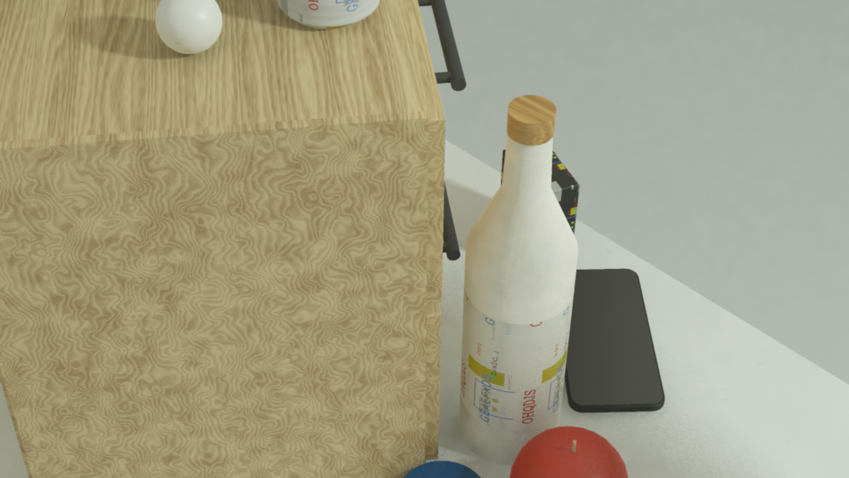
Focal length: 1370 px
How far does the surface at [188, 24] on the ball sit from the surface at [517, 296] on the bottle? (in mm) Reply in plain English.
Between the surface at [517, 296] on the bottle and the surface at [188, 24] on the ball, the distance is 277 mm.
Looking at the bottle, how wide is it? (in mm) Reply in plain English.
The width of the bottle is 74 mm.
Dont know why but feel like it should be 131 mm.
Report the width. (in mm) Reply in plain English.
The span of the bottle from edge to edge is 74 mm.
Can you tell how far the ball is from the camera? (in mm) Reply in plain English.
The camera sees the ball at a depth of 810 mm.
